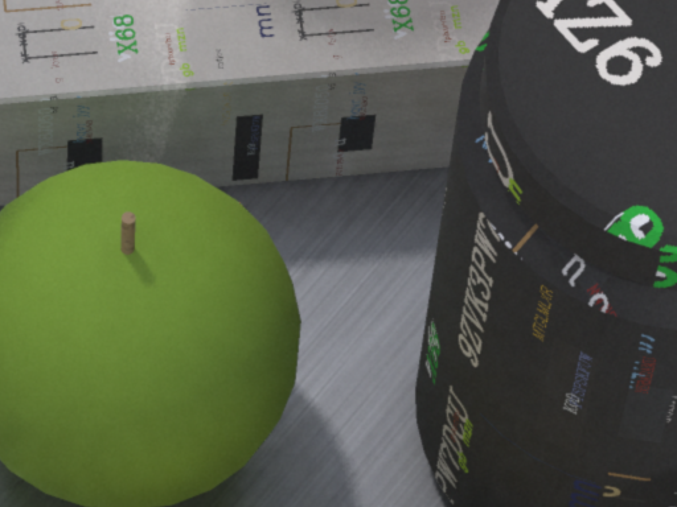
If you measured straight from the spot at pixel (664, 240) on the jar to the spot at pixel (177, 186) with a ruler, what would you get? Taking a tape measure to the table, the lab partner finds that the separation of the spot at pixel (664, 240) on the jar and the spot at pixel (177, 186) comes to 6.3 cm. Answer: 6.3 cm
